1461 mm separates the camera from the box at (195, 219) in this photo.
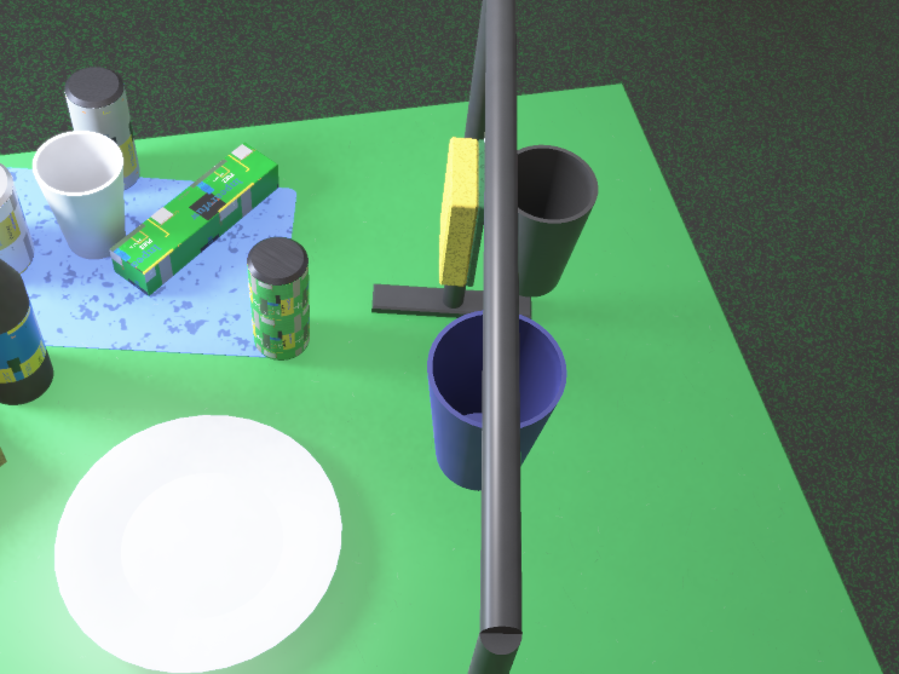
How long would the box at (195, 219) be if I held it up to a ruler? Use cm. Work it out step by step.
Distance from the camera = 146.1 cm (as stated)
Edges: (123, 277), (267, 157)
Size in pixels = √((267 - 123)² + (277 - 157)²) = 187 px
Focal length ≈ 1230 px
Real size = distance from the camera × size in pixels / focal length = 146.1 × 187 / 1230 = 22.2 cm
